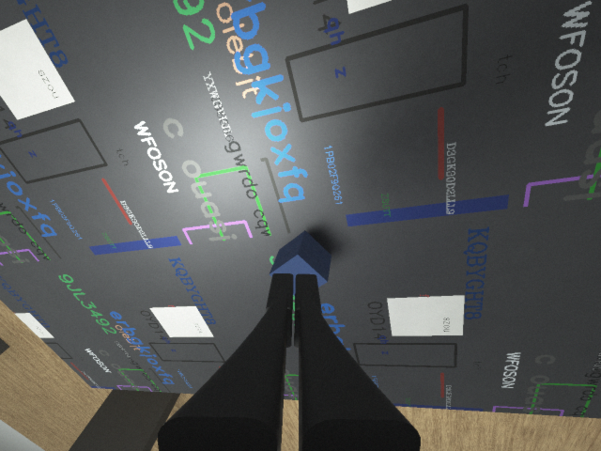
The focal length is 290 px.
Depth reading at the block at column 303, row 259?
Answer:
0.21 metres
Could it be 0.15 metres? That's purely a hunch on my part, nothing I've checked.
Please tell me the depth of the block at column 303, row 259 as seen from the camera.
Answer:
0.21 metres
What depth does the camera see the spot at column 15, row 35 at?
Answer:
0.194 metres
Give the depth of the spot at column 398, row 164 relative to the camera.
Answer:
0.194 metres
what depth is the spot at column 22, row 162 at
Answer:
0.252 metres
